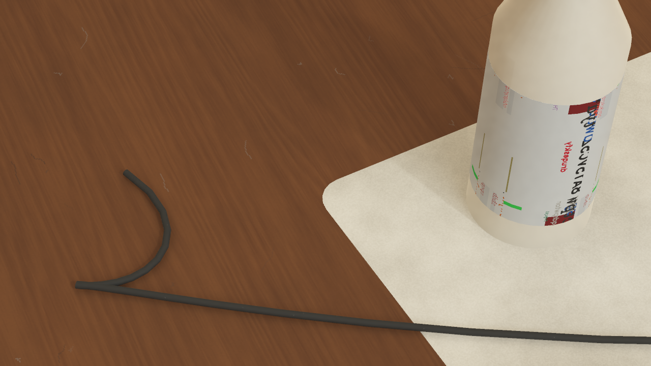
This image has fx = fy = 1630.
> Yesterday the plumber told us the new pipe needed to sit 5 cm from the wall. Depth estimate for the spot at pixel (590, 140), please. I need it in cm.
66.5
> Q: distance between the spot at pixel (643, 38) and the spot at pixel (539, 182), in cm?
16
